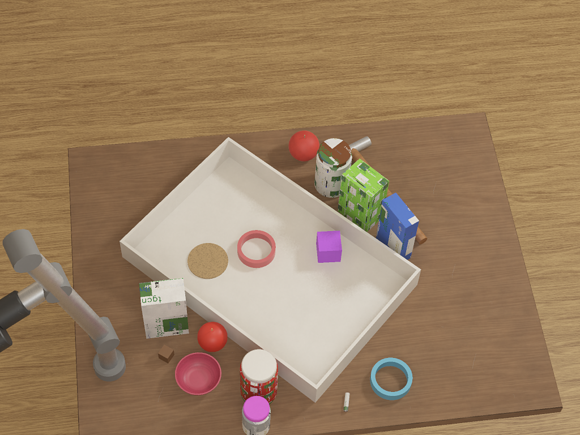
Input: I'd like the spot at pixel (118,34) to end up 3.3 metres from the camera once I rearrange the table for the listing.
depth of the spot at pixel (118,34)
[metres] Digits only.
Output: 4.3
